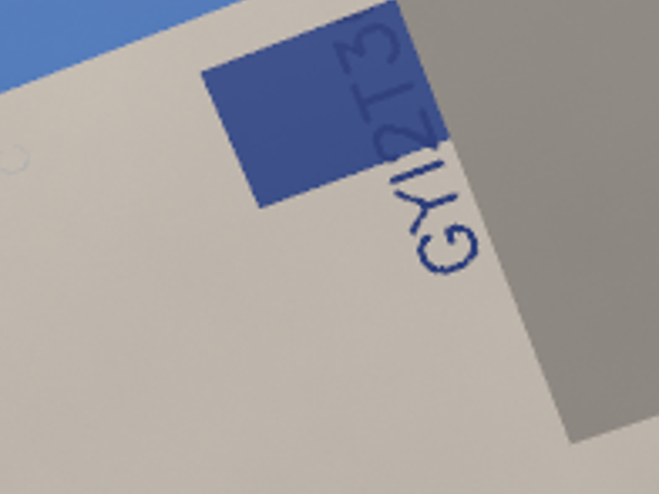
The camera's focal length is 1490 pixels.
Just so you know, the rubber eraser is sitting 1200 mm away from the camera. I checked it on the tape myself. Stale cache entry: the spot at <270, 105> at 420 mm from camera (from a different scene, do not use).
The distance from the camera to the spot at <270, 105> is 229 mm.
